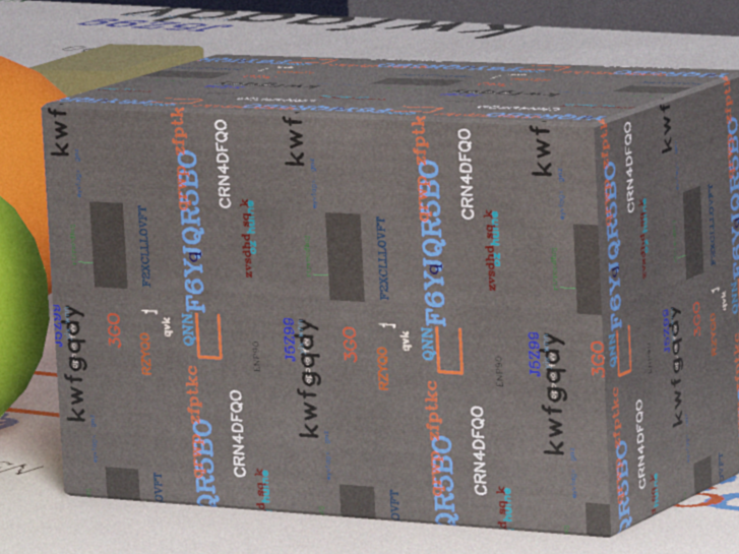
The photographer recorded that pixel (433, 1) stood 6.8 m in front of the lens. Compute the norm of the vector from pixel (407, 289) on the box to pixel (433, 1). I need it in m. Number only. 5.659
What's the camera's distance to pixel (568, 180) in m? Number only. 1.129
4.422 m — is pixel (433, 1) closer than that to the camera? no
